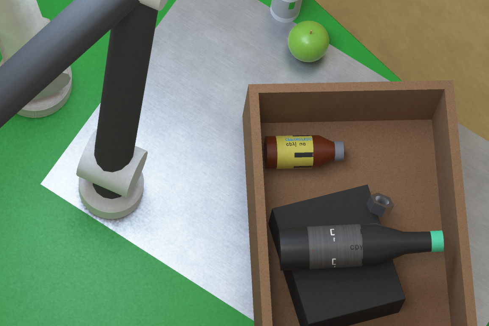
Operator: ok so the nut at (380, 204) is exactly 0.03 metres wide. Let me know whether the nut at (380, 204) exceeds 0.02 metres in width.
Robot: yes
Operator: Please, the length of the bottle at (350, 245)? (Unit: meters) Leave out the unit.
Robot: 0.19
